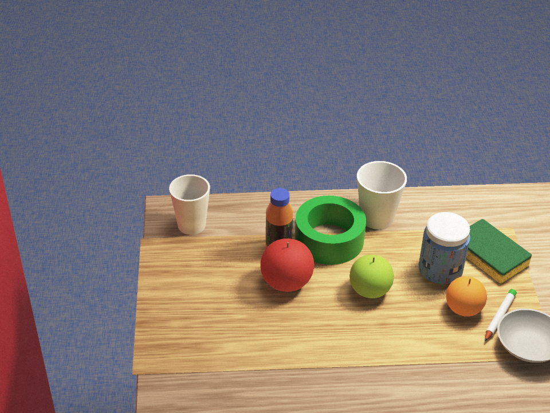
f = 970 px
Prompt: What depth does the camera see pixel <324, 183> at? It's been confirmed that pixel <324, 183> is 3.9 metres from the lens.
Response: 3.9 metres

